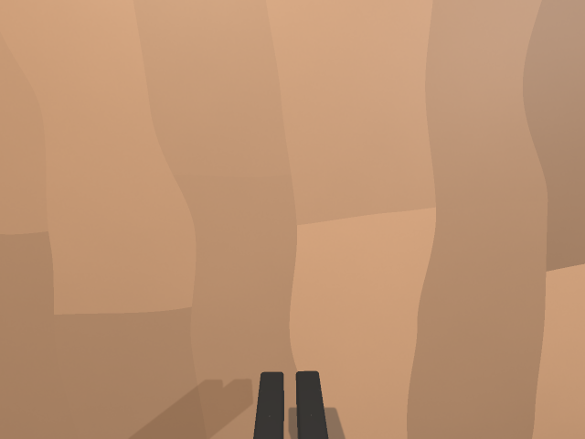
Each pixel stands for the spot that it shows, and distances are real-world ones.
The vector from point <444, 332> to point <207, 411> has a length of 9 cm.
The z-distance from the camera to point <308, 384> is 10 cm.
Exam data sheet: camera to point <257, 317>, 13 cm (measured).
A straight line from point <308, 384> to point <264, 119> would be 8 cm long.
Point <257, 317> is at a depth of 13 cm.
